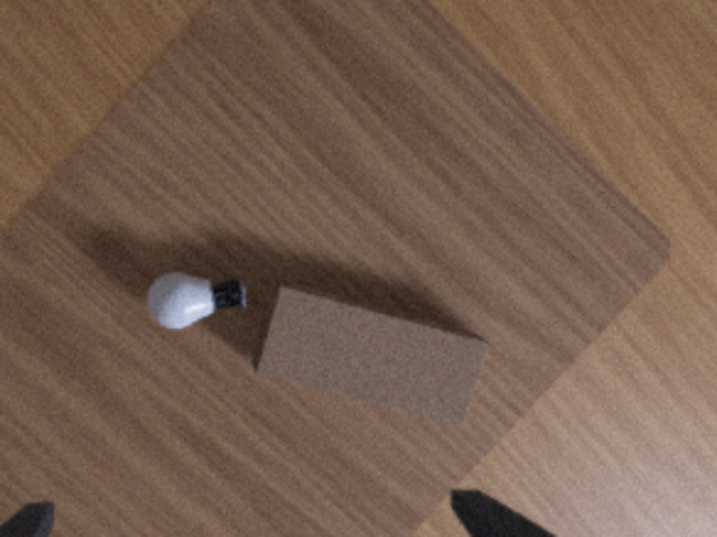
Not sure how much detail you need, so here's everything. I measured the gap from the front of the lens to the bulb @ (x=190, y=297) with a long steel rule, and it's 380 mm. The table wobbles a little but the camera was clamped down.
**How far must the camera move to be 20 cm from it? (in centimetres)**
18 cm

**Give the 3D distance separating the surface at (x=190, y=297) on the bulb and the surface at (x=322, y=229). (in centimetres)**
roughly 8.3 cm

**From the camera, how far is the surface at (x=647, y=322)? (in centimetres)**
roughly 46.6 cm

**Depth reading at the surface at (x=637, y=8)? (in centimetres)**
roughly 44.1 cm

